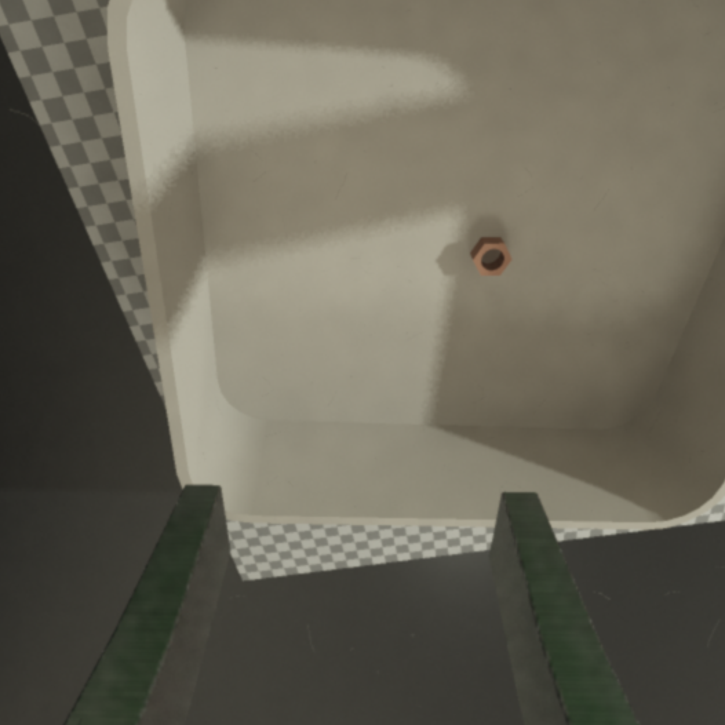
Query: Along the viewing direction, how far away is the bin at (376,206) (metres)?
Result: Approximately 0.262 metres.
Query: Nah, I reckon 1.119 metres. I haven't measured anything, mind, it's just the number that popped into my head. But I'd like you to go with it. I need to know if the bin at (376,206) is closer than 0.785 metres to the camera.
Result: Yes
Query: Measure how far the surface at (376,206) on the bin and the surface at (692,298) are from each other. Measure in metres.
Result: Close to 0.169 metres.
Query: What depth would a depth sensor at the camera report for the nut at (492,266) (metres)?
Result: 0.275 metres.
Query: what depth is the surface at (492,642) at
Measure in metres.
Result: Around 0.473 metres.
